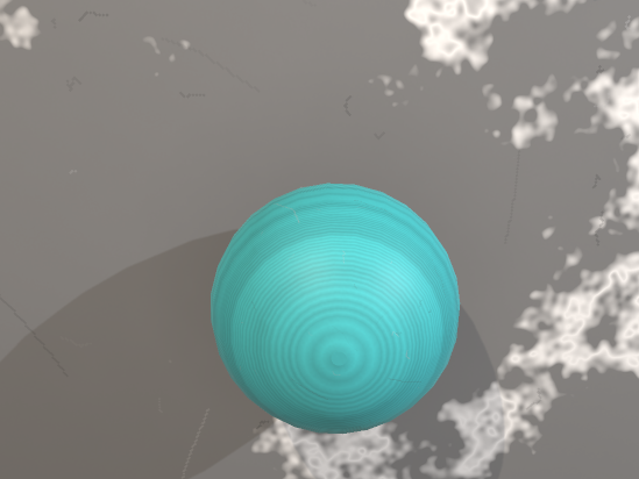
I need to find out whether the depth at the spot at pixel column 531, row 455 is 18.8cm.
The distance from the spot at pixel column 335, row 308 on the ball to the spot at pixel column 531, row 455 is 12.4cm.
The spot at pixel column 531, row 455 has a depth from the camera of 23.8cm.
